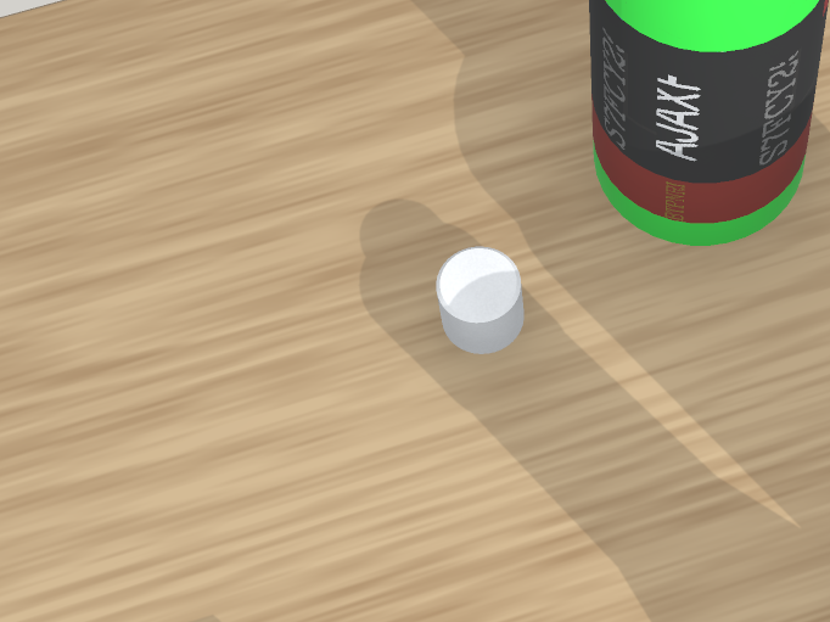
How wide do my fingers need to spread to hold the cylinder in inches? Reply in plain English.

Maybe 0.9 inches.

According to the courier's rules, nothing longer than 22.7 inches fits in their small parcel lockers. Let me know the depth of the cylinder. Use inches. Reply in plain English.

25.5 inches from the camera.

